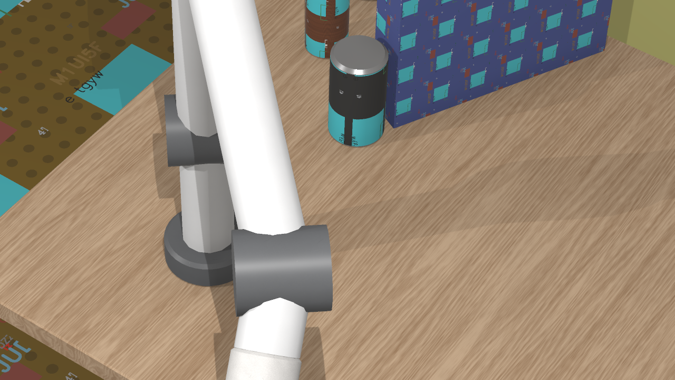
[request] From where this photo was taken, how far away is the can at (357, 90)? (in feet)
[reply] 7.3 feet.
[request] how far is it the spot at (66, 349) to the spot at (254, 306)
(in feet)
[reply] 1.7 feet.
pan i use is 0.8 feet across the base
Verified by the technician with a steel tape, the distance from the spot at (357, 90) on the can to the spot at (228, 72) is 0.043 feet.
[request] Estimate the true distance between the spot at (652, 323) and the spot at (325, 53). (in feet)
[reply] 1.8 feet.
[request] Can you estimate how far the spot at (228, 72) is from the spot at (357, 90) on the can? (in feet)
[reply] Roughly 1.8 feet. The 0.043 feet figure must have the wrong number or unit.
